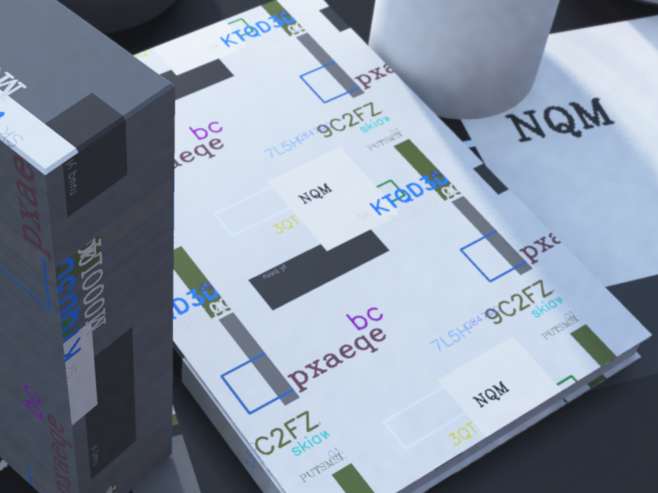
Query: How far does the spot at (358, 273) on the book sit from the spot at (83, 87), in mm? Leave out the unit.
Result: 194
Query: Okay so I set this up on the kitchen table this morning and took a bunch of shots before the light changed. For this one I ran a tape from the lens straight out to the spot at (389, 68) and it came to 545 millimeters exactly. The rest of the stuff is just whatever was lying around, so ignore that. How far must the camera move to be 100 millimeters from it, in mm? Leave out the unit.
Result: 445
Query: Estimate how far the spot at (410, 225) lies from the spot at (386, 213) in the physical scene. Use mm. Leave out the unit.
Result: 10
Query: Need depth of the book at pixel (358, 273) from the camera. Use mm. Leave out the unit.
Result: 476
